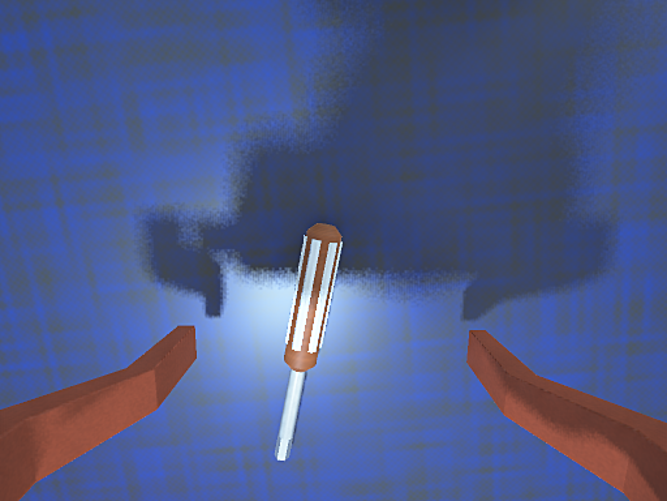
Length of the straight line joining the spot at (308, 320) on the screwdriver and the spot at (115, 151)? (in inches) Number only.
3.7
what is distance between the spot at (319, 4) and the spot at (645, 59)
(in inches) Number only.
4.6
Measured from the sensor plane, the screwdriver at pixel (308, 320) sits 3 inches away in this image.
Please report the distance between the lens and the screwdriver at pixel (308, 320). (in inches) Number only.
3
